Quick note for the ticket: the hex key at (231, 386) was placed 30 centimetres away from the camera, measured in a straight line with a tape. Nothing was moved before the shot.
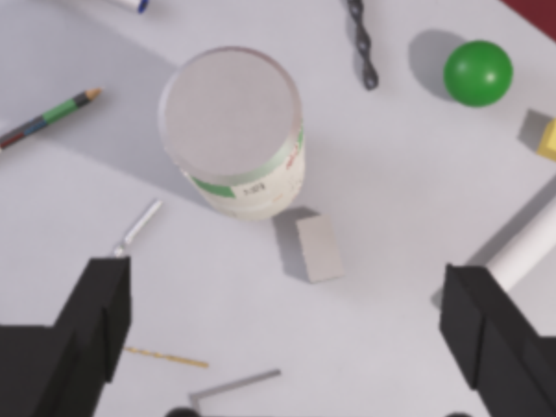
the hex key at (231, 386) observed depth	30 centimetres
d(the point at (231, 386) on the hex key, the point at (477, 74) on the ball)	16 centimetres
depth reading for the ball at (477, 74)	29 centimetres
